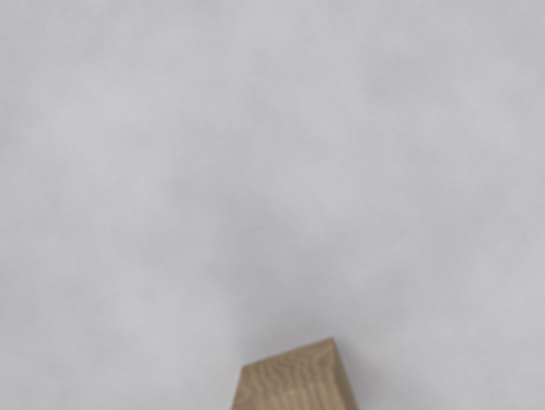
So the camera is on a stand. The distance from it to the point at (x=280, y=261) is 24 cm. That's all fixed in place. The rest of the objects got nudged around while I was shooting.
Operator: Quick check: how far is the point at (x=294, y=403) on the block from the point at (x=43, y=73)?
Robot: approx. 13.7 cm
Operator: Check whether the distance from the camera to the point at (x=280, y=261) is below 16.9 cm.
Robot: no
